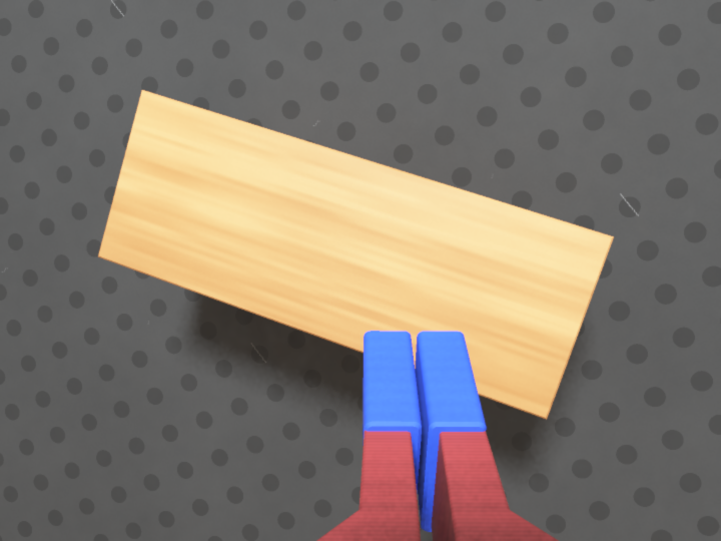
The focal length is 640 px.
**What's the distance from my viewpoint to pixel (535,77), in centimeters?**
Close to 24.8 cm.

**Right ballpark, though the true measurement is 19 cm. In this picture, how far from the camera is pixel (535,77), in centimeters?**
The depth is 19 cm.

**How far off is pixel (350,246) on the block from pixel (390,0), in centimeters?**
9.6 cm

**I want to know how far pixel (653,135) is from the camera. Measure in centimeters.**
The depth is 18.5 cm.

